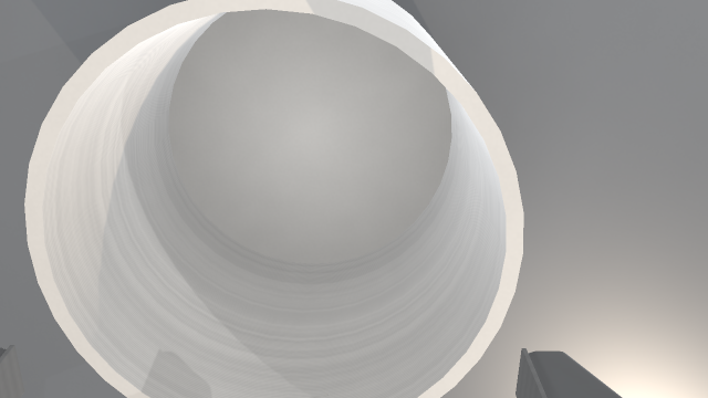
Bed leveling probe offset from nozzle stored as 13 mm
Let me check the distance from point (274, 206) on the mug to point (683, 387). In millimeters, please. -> 148
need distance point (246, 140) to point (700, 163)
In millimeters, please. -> 132
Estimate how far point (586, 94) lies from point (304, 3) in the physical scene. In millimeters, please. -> 113
